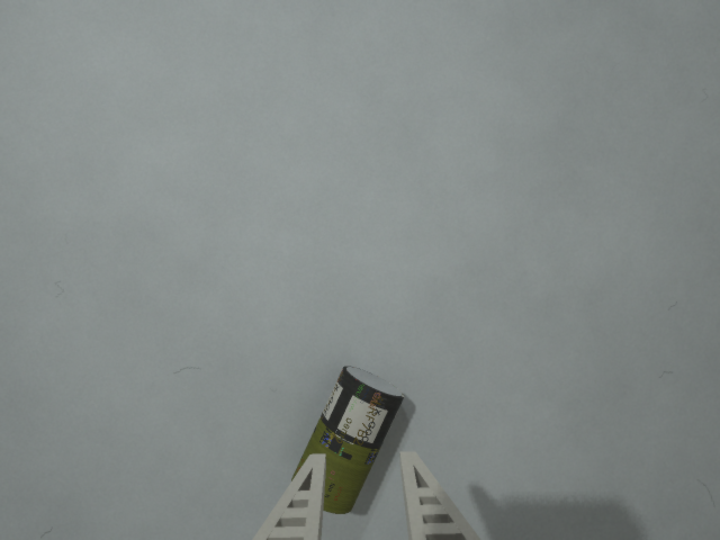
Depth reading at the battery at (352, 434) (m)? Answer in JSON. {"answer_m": 0.239}
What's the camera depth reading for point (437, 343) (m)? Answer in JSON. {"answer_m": 0.277}
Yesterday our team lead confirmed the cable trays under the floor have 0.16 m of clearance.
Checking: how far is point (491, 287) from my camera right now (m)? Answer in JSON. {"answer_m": 0.279}
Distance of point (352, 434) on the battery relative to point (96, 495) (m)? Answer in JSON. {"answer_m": 0.13}
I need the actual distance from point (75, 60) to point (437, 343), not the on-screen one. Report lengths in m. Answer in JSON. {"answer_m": 0.218}
